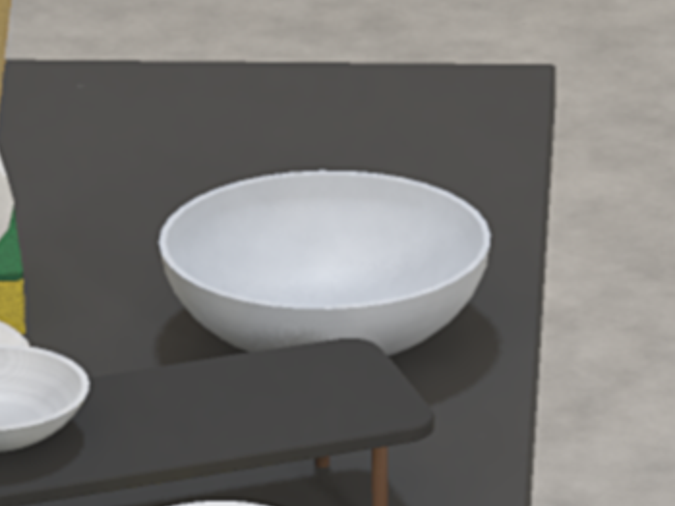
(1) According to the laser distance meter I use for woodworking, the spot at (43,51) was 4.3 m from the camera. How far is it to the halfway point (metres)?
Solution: 2.15 meters
